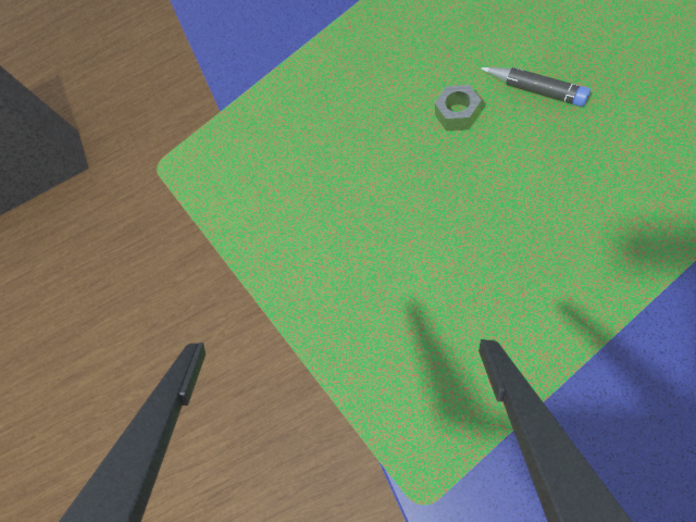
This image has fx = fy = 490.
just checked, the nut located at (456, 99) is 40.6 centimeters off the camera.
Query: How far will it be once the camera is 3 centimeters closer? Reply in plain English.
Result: It works out to 37.6 centimeters.
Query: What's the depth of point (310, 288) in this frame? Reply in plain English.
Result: 38 centimeters.
